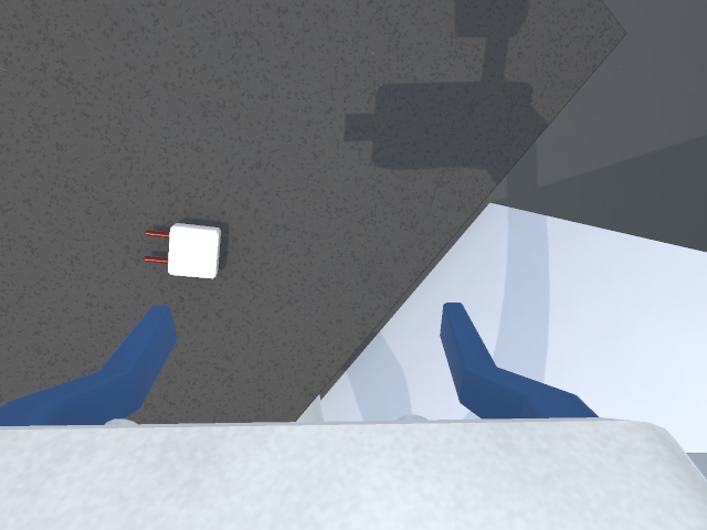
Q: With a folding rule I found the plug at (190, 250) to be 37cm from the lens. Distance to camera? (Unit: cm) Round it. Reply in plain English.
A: I'll go with the given 37cm.
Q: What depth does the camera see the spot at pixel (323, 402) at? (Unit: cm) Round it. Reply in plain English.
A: 140cm.
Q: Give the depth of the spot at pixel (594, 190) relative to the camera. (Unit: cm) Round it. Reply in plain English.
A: The camera is 141cm from the spot at pixel (594, 190).
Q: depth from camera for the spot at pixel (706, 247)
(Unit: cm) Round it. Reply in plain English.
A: 154cm.
